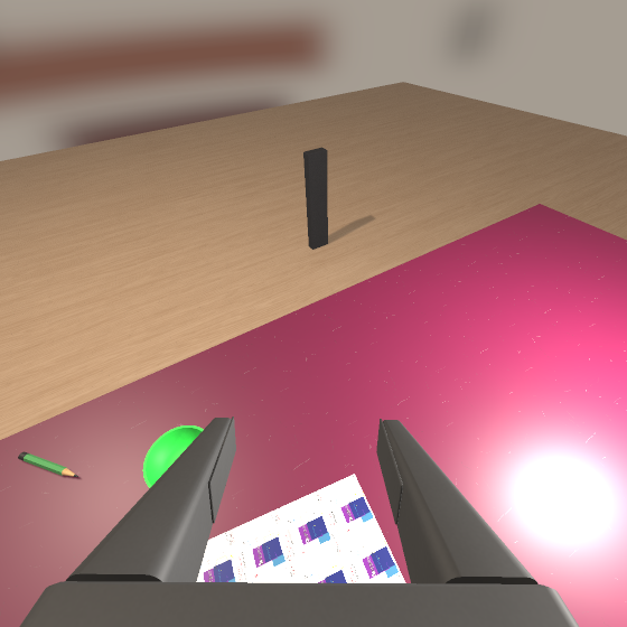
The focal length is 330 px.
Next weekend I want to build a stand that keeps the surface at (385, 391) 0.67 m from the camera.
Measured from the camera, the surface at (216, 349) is 0.54 m away.
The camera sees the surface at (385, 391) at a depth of 0.48 m.
